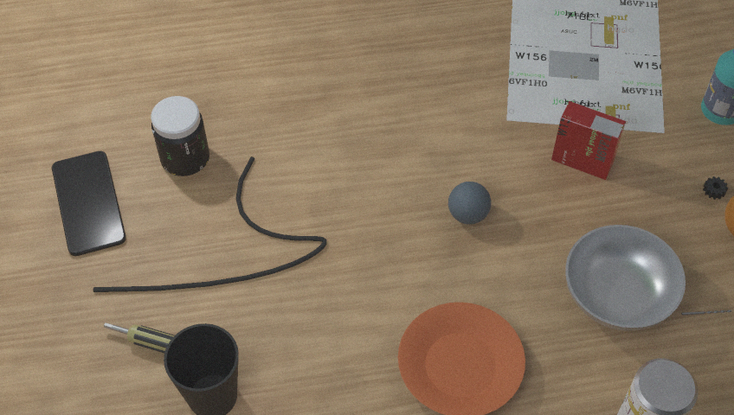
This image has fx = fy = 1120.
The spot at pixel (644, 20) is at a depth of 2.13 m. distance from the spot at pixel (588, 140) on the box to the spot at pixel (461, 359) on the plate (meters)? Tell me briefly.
0.43 m
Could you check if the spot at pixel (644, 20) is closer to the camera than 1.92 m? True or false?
False.
